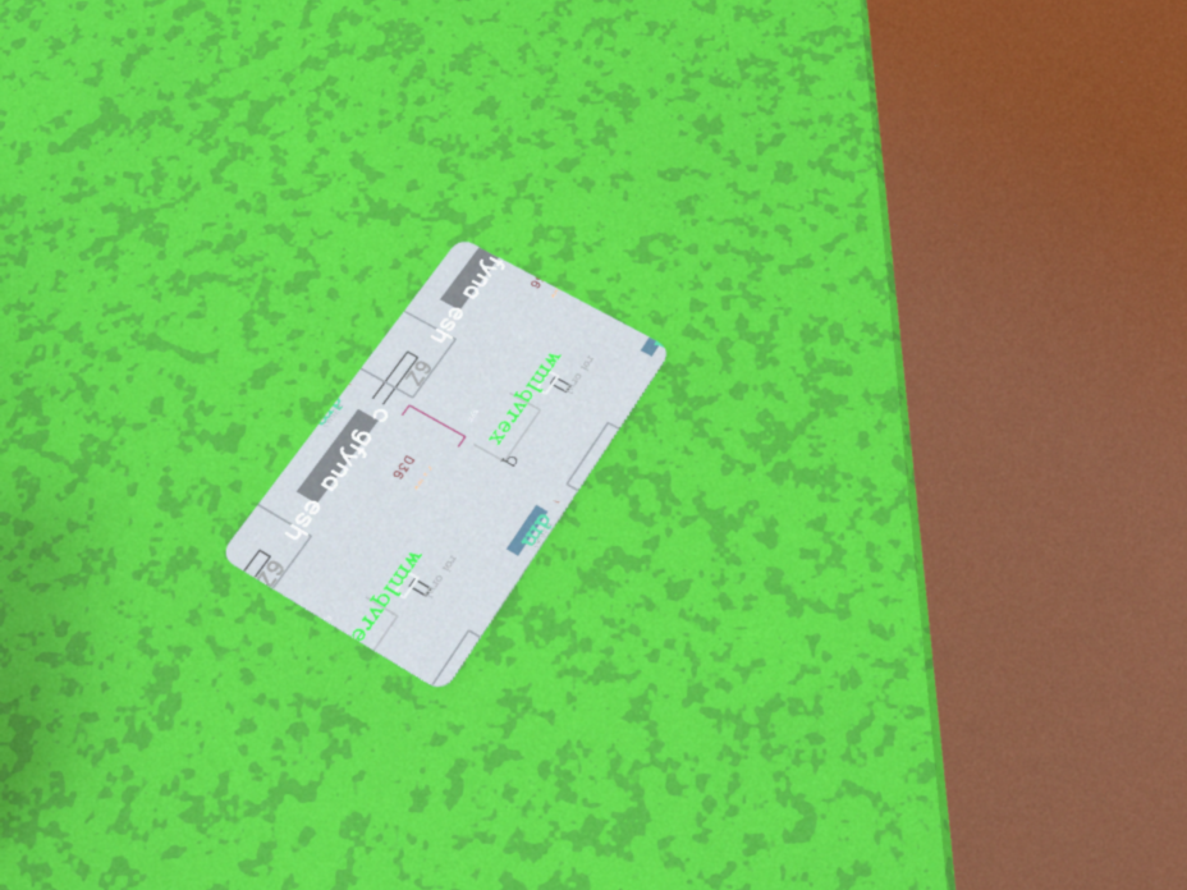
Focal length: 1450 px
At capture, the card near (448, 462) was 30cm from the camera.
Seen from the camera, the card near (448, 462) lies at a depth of 30cm.
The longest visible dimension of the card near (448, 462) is 9cm.
